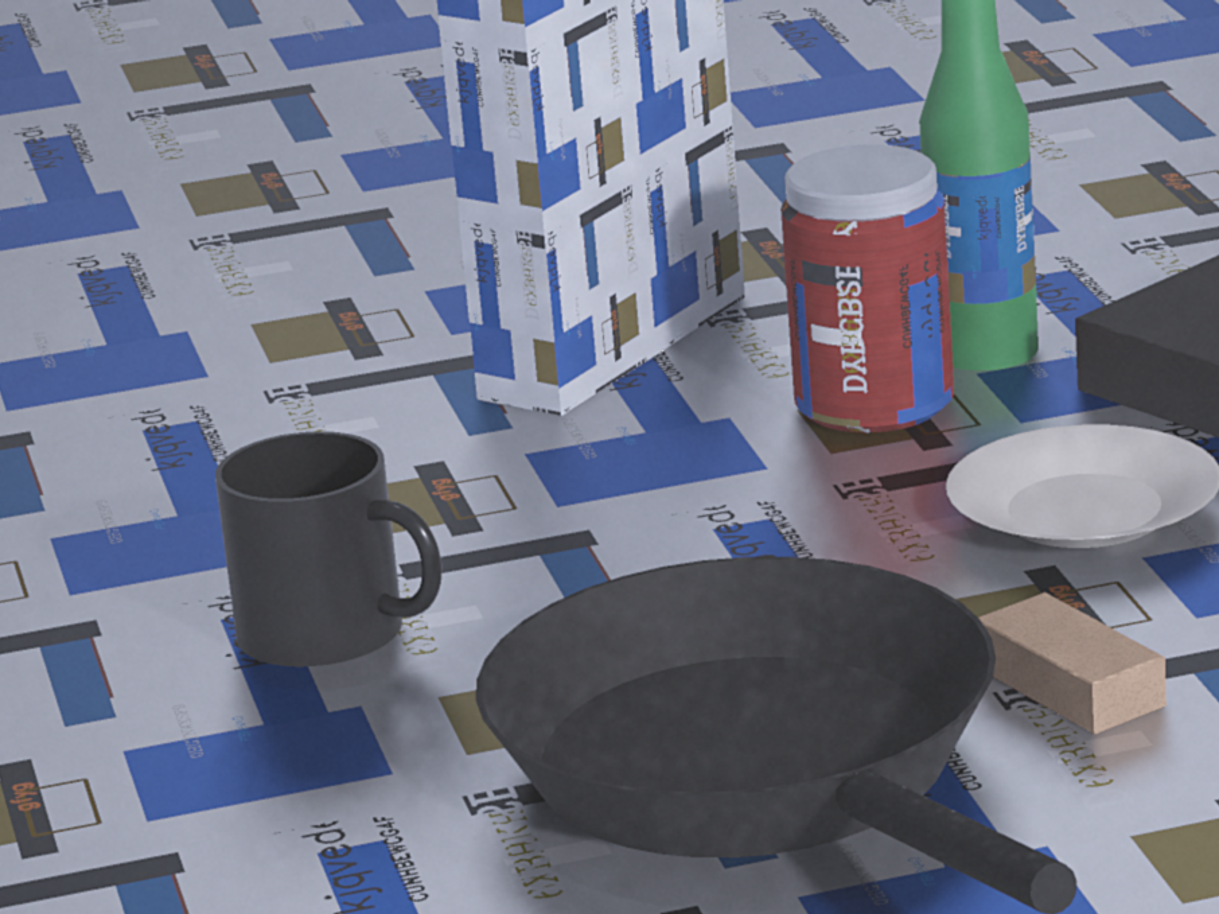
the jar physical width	0.09 metres.
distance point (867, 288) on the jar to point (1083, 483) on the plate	0.16 metres.
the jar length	0.15 metres.
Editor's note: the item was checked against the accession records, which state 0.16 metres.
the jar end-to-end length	0.16 metres.
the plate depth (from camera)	2.34 metres.
